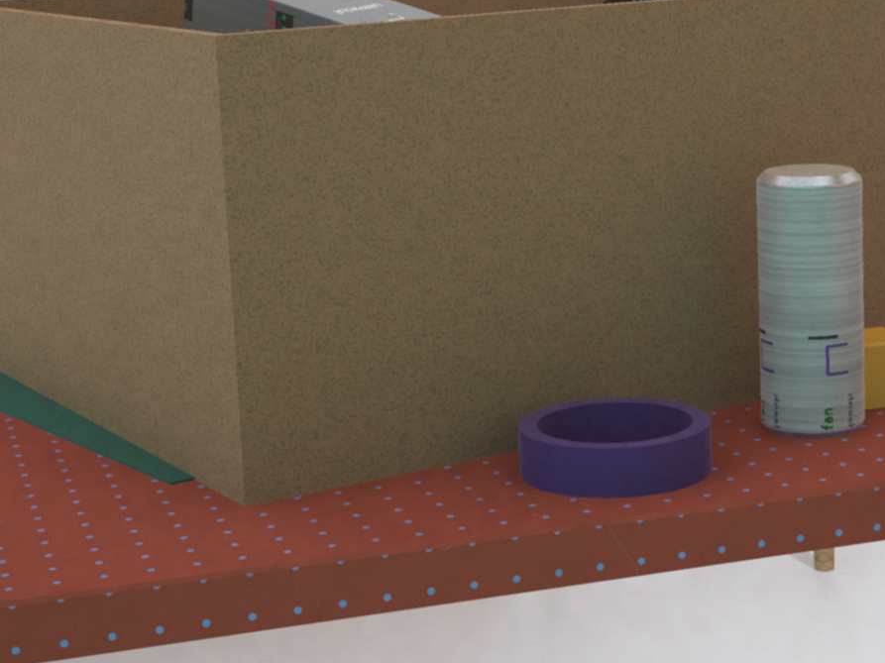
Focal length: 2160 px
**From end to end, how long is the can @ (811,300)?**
13.8cm

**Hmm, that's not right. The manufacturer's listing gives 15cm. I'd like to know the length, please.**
15cm

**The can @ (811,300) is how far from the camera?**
116.7cm

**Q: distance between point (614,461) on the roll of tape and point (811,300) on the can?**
15.6cm

